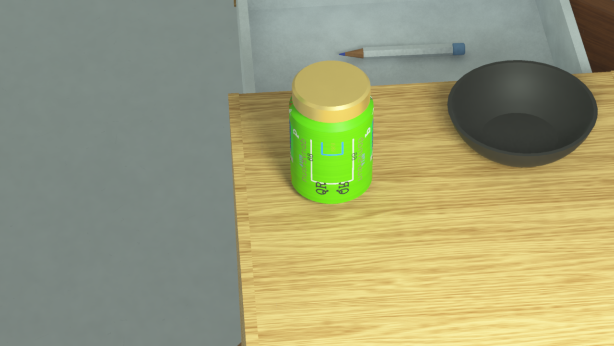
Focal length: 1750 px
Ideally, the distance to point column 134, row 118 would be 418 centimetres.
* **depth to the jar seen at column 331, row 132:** 124 centimetres
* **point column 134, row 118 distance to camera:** 338 centimetres
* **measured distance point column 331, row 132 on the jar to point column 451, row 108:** 12 centimetres
